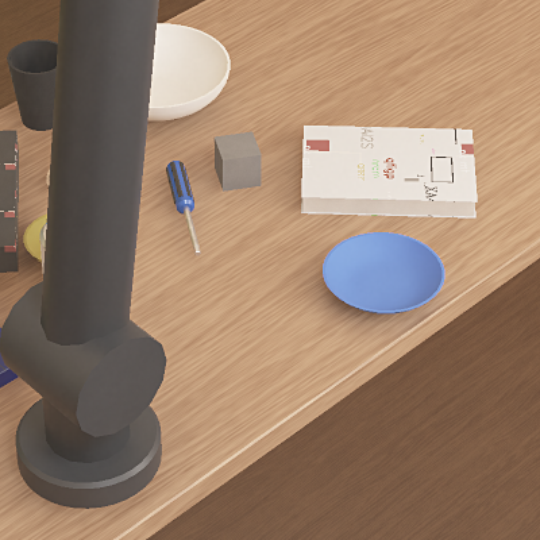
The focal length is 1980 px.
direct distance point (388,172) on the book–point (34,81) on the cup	0.42 m
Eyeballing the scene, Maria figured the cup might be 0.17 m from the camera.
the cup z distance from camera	2.26 m
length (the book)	0.19 m
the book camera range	2.22 m
